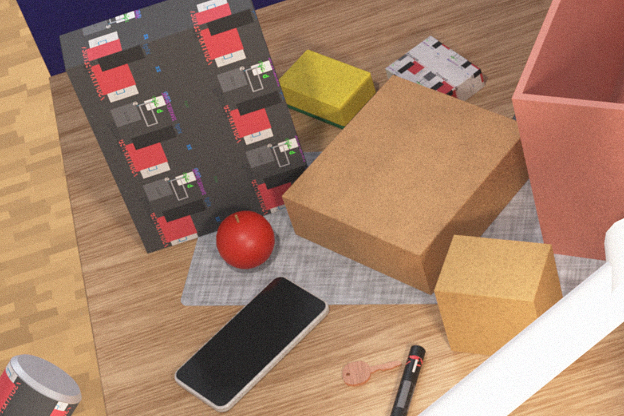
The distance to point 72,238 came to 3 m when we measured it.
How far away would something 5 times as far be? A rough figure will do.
15 m
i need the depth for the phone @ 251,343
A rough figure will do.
Roughly 2 m
